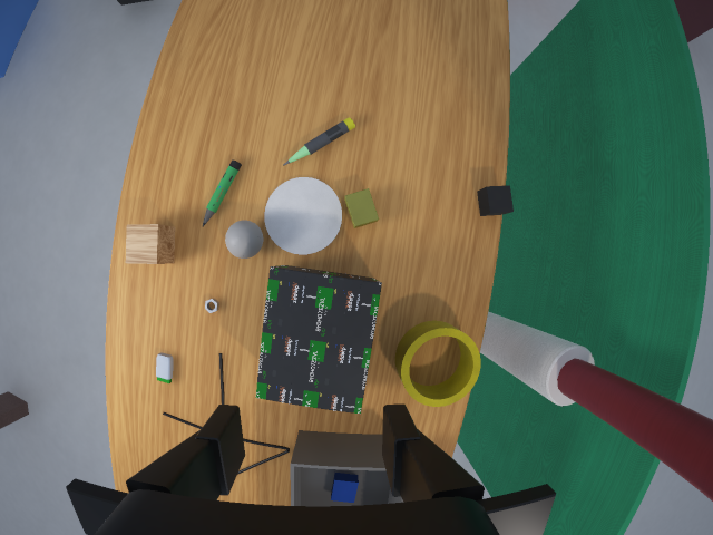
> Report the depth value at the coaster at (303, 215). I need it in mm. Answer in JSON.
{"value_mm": 416}
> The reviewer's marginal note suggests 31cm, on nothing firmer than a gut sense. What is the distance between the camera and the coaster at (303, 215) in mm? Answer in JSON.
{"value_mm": 416}
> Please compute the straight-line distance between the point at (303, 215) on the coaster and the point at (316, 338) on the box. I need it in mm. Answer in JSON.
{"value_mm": 155}
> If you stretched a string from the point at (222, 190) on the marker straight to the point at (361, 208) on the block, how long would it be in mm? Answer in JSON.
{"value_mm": 170}
